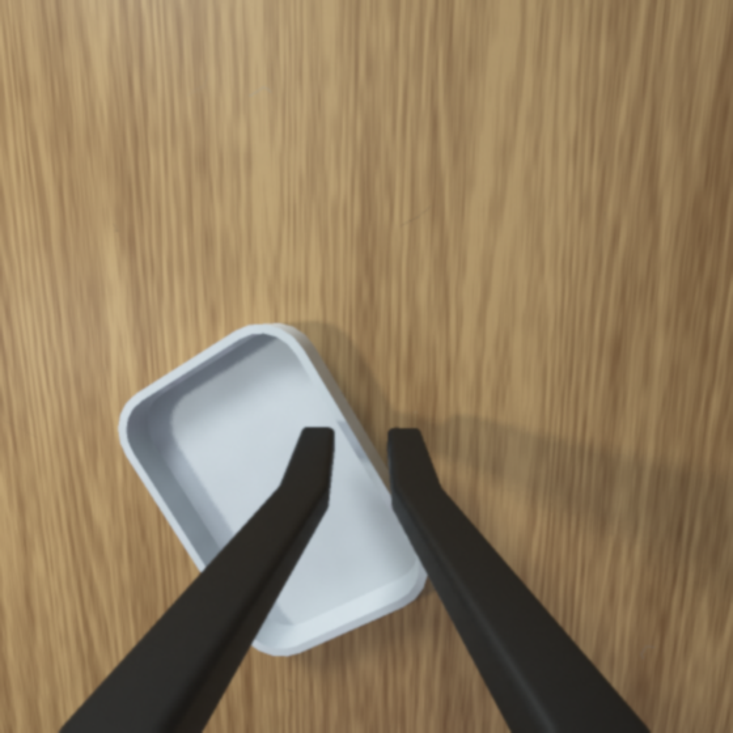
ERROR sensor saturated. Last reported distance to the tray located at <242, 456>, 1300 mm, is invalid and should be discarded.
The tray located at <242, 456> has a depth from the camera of 132 mm.
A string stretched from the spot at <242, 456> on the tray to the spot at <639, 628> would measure 144 mm.
